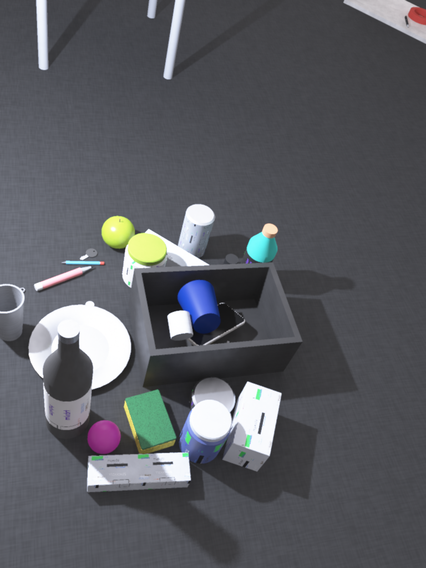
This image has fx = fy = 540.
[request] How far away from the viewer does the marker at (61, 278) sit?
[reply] 114.7 cm from the camera.
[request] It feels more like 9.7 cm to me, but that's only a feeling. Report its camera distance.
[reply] Somewhere near 114.7 cm.
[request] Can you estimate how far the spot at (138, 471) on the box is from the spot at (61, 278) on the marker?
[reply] roughly 45 cm
